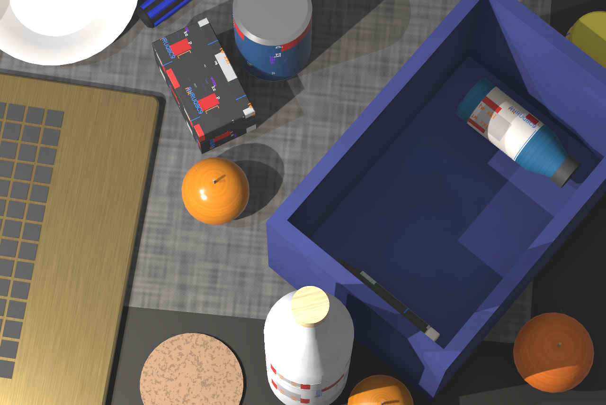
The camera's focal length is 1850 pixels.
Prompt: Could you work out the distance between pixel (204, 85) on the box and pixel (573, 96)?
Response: 0.34 meters.

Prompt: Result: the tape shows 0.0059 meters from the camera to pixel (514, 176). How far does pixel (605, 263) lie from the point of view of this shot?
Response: 1.76 meters.

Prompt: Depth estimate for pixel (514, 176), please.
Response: 0.0059 meters can't be right. It looks like about 1.78 meters.

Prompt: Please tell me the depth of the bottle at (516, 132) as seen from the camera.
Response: 1.74 meters.

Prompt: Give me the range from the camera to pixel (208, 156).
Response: 1.79 meters.

